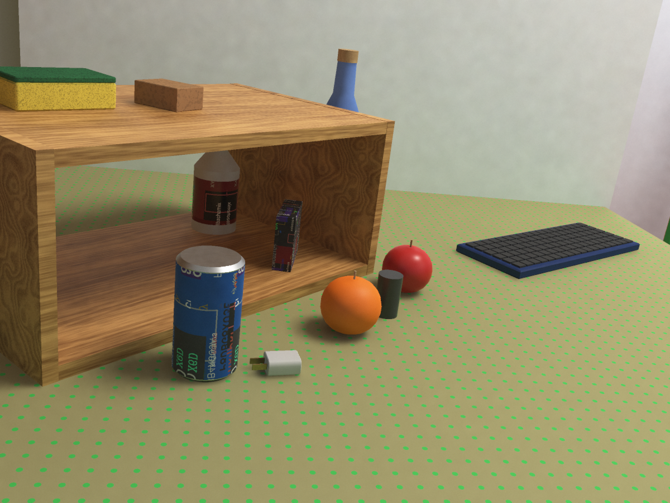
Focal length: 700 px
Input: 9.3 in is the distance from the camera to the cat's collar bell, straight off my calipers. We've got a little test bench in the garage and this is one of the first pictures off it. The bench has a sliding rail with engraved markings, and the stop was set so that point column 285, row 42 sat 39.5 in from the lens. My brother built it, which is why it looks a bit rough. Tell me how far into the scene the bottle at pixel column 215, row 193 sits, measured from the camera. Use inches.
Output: 29.8 in.
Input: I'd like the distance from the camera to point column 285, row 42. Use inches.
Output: 39.5 in.
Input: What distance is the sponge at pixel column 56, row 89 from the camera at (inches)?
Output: 21.2 in.
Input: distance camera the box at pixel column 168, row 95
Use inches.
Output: 23.7 in.
